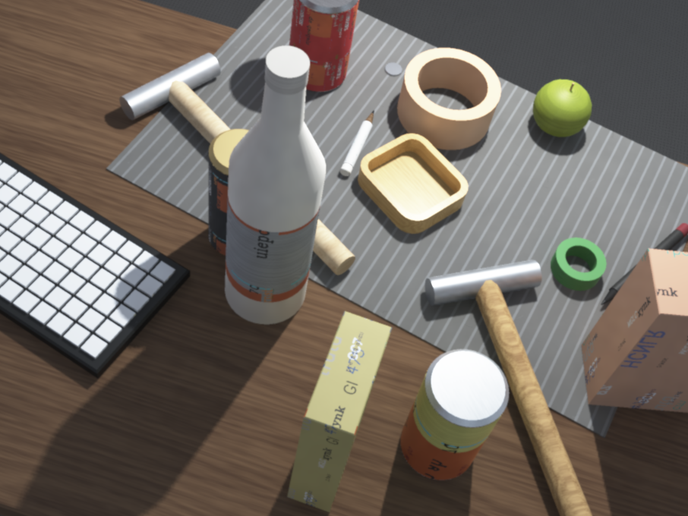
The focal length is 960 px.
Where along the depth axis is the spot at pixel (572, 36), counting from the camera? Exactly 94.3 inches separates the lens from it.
94.3 inches from the camera.
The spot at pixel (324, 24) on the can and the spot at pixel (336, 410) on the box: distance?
17.7 inches
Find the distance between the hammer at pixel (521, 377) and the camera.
Depth: 33.7 inches.
